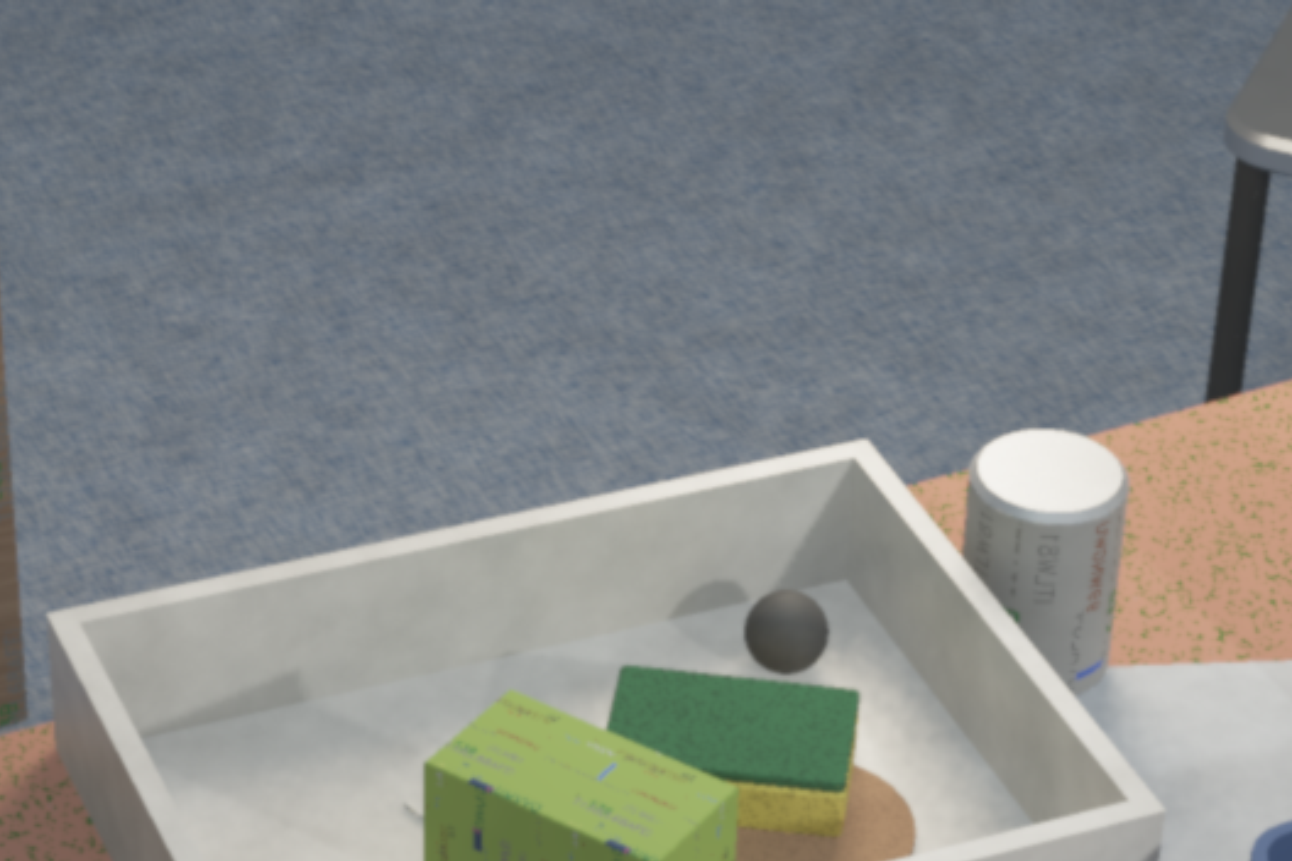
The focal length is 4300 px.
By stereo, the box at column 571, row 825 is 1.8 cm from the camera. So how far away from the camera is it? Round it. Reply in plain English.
I think there's been a mix-up: it looks like 1.8 m, not 1.8 cm.
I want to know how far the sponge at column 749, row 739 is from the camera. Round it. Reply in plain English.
About 1.9 m.
